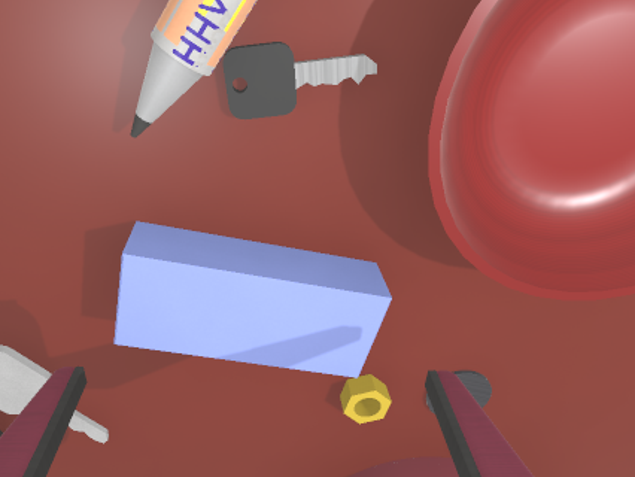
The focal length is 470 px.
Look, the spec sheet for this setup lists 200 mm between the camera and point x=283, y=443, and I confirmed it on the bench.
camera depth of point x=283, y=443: 200 mm
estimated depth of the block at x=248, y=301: 136 mm
